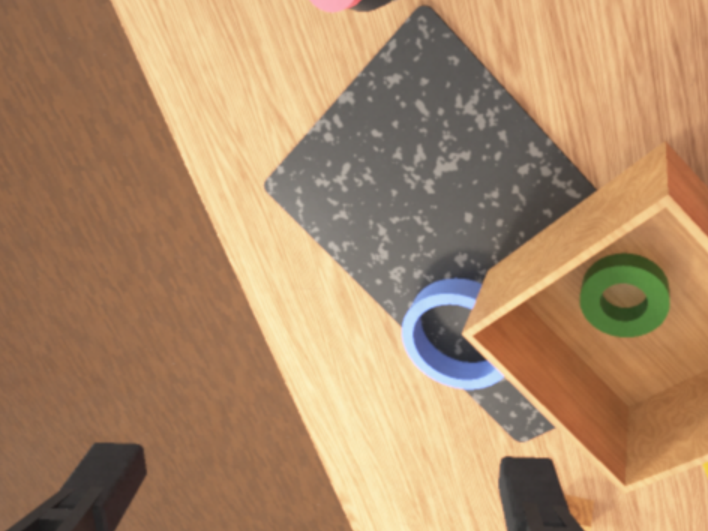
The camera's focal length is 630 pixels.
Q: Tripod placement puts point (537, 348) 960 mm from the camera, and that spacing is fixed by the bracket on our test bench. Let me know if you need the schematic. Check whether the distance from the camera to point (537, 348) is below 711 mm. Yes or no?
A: No.
